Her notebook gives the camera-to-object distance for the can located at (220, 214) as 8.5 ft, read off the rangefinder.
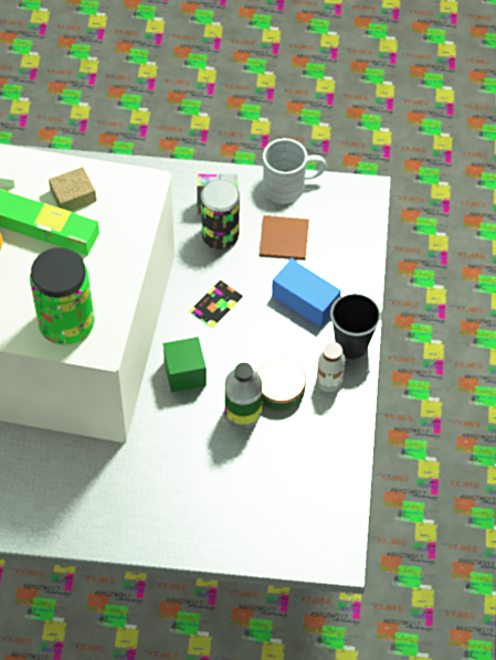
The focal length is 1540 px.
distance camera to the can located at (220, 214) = 8.5 ft.
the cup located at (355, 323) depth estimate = 8.5 ft.
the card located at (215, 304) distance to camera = 8.6 ft.
